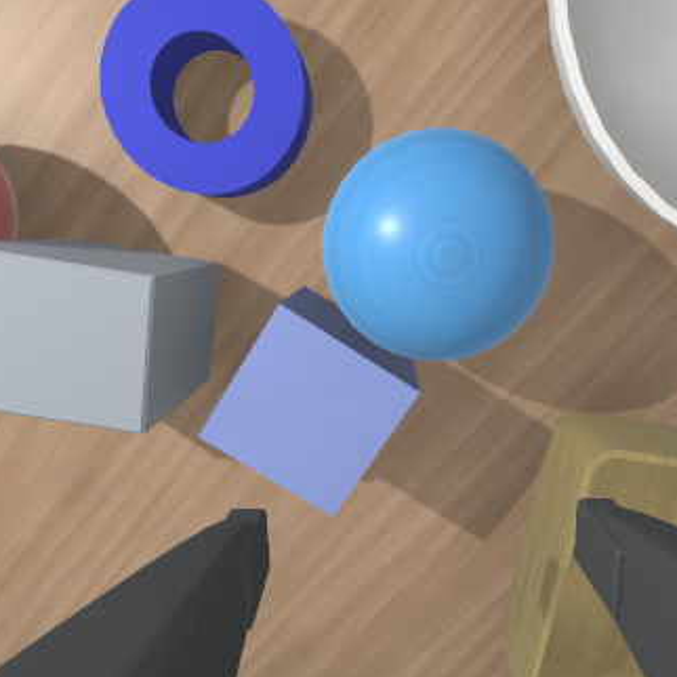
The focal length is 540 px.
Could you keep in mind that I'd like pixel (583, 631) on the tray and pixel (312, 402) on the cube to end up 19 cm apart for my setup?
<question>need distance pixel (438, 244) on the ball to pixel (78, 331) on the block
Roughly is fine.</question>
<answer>Looks like 10 cm.</answer>
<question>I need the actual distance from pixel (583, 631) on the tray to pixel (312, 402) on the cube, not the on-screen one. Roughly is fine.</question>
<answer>Looks like 16 cm.</answer>
